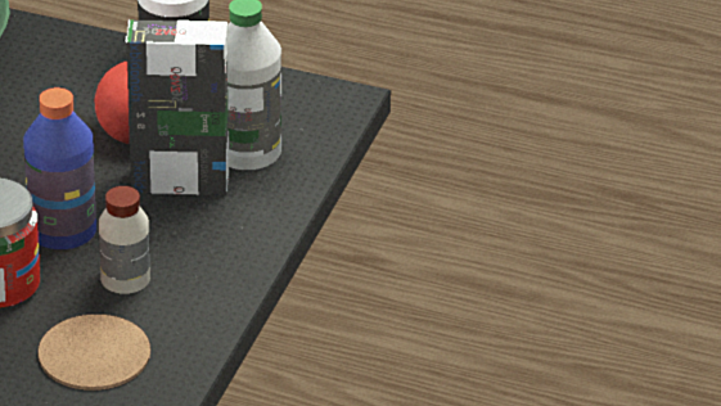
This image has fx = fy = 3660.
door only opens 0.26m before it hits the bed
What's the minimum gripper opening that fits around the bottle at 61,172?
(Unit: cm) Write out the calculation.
Depth ≈ 331.1 cm
Edges: (26, 170), (93, 167)
Size in pixels = √((93 − 26)² + (170 − 167)²) = 67 px
Actual size = depth × size in pixels ÷ focal length = 331.1 × 67 ÷ 3660 = 6.1 cm
